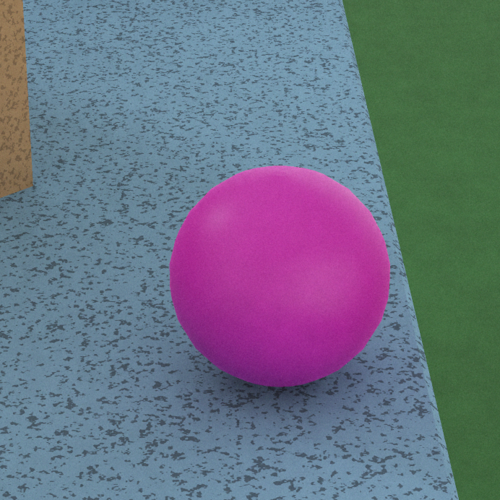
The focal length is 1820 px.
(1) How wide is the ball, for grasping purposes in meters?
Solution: 0.055 m.
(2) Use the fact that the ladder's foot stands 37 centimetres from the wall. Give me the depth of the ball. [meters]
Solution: 0.441 m.
